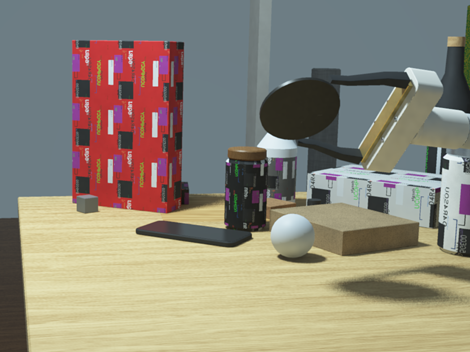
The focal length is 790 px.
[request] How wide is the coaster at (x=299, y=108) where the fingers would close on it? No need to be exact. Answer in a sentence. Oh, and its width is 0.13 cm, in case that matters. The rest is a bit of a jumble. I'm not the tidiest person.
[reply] It looks closer to 9 cm, so I'd double-check that 0.13 cm.
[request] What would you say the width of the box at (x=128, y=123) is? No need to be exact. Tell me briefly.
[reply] About 19 cm across.
